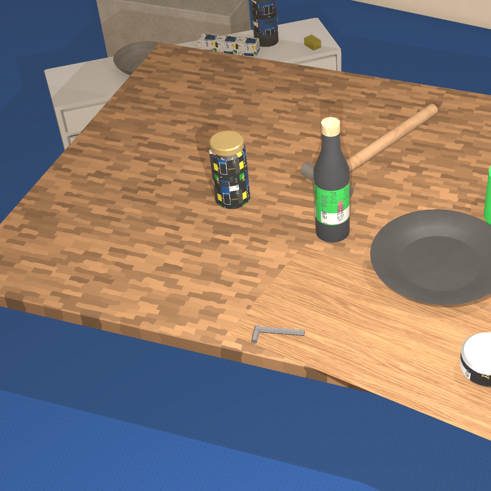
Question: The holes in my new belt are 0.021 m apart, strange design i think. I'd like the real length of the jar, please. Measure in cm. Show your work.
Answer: Distance ~ 165.9 cm
Opposite edges: (225, 131), (233, 208)
Span in pixels = sqrt((233 - 225)**2 + (208 - 131)**2) = 77 px
Focal length ~ 940 px
Actual span = distance * span in pixels / focal length = 165.9 * 77 / 940 = 13.6 cm
